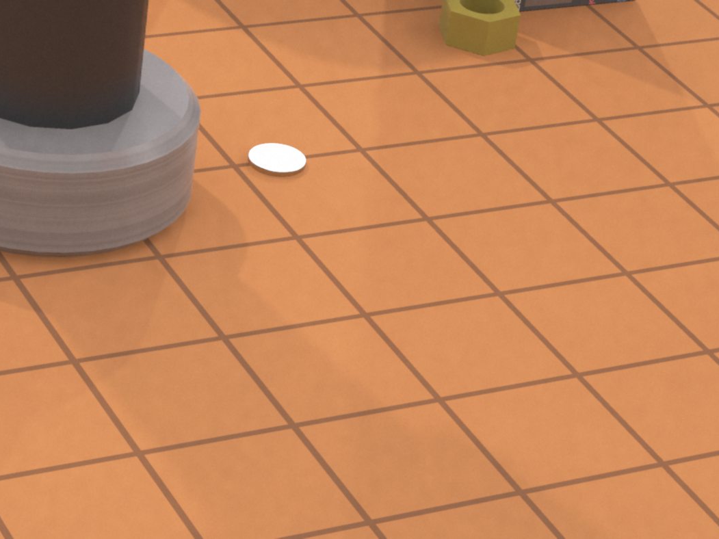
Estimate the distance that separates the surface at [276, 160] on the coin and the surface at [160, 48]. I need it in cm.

8.7 cm

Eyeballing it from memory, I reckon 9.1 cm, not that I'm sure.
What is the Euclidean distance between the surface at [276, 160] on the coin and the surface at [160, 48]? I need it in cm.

8.7 cm

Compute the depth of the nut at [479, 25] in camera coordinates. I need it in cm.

94.3 cm

